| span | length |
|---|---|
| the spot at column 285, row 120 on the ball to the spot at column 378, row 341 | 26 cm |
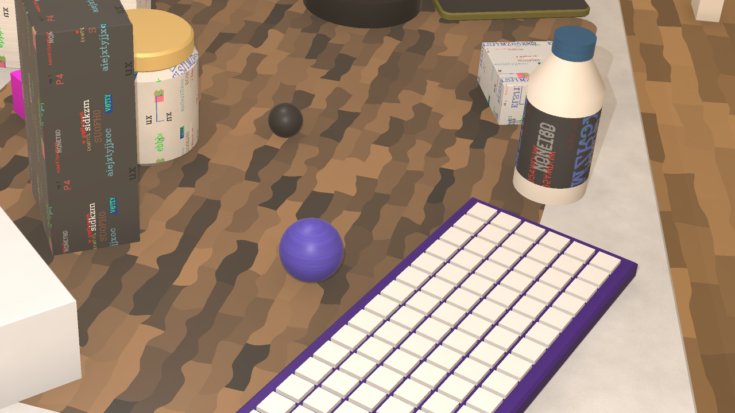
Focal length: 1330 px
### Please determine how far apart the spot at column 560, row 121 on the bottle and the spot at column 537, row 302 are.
15.1 cm

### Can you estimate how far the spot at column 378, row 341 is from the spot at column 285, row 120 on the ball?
26 cm

